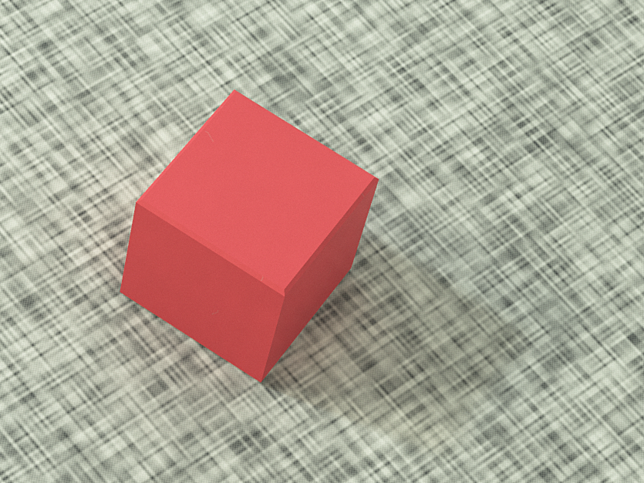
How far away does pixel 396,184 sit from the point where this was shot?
Close to 94.7 cm.
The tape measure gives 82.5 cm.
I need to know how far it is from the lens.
82.5 cm from the camera.
